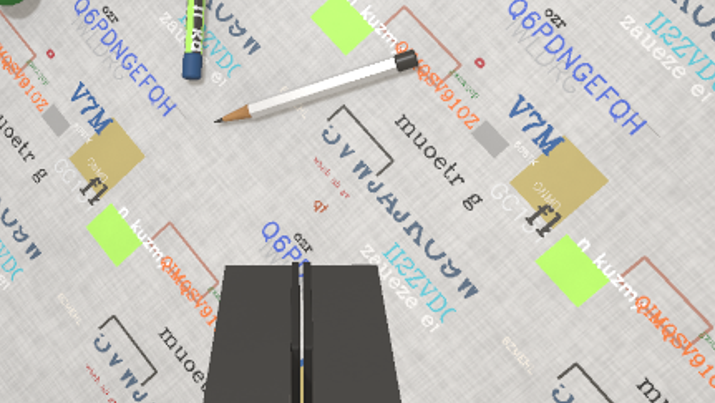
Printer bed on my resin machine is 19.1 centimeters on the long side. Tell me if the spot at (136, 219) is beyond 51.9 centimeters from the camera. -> No.
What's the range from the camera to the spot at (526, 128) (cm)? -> 37.7
